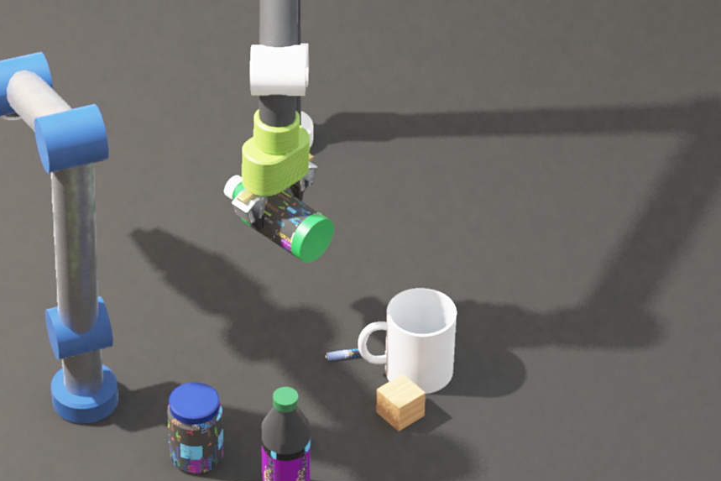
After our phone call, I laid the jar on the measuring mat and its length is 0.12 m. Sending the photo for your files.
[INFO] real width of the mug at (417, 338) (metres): 0.14
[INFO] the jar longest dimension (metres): 0.12
